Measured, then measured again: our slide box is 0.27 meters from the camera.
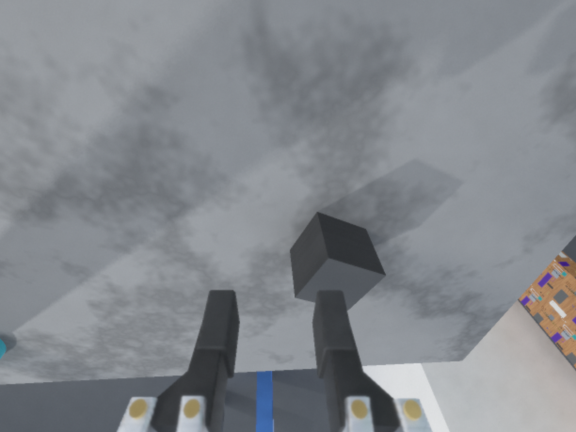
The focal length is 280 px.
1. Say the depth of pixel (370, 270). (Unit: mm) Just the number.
176
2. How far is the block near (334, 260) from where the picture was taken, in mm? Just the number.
167
